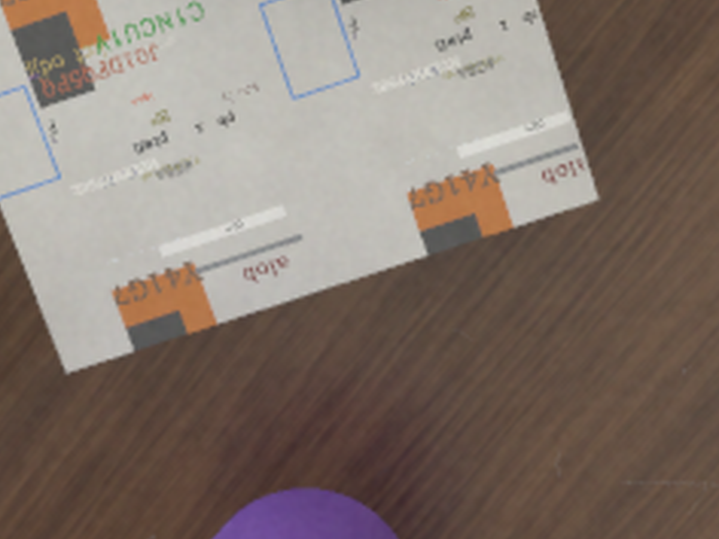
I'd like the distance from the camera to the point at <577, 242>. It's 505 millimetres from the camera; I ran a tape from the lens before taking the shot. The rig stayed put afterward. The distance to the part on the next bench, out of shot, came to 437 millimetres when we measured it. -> 505 millimetres
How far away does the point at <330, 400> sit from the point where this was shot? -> about 520 millimetres
